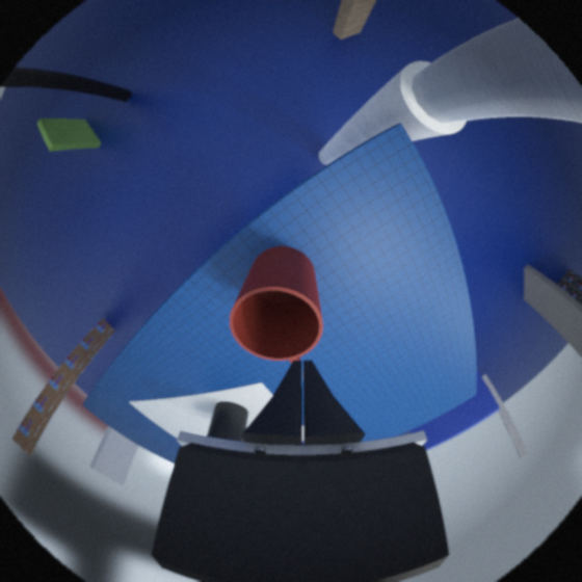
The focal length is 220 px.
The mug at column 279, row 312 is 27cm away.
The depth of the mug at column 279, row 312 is 27cm.
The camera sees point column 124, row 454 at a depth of 112.2cm.
